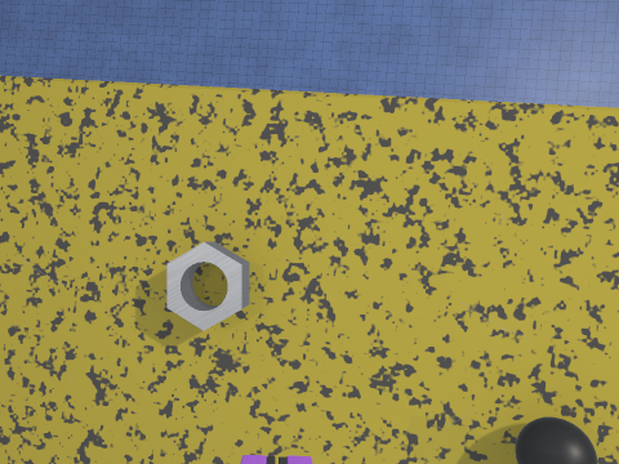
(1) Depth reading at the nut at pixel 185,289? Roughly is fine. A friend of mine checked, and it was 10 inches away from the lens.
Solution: 10 inches
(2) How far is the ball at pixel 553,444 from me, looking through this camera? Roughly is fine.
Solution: About 9 inches
